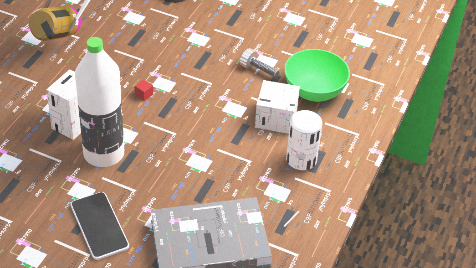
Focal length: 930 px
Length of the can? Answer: Estimated 0.13 m.
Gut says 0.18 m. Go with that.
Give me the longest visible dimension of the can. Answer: That's around 0.13 m.
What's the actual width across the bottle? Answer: Something like 0.09 m.
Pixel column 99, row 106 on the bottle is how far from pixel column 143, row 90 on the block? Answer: approx 0.26 m
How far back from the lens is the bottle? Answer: It's 1.84 m away.
